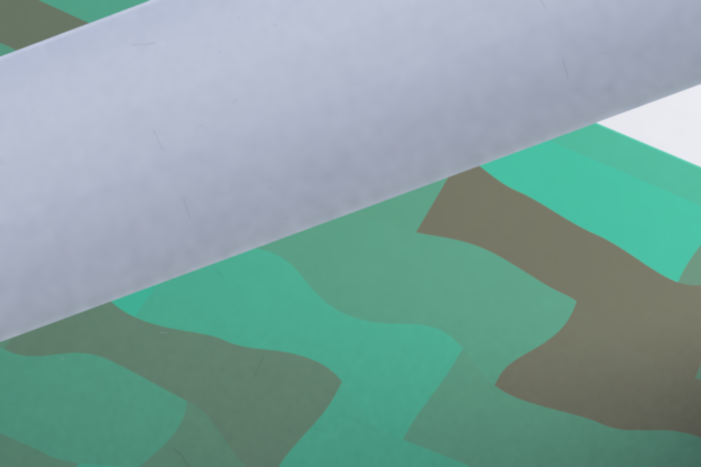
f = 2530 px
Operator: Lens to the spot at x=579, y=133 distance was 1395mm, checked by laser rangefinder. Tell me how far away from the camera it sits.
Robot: 1395mm
